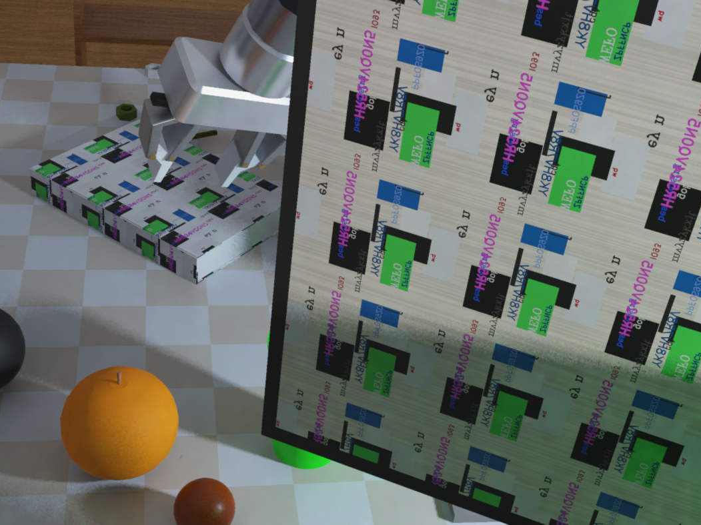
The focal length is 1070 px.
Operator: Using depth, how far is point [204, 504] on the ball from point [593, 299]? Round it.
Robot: In the real scene, point [204, 504] on the ball and point [593, 299] are separated by 31 centimeters, point to point.
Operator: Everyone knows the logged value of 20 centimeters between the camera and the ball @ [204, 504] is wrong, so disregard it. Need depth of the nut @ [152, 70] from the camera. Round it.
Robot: The depth of the nut @ [152, 70] is 123 centimeters.
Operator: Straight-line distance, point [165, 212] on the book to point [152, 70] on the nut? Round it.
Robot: Going straight from point [165, 212] on the book to point [152, 70] on the nut covers 32 centimeters.
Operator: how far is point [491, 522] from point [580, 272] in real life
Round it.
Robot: Measured point to point, point [580, 272] and point [491, 522] are 30 centimeters apart.
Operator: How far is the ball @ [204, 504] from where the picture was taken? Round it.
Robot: In camera coordinates, the ball @ [204, 504] has a depth of 68 centimeters.
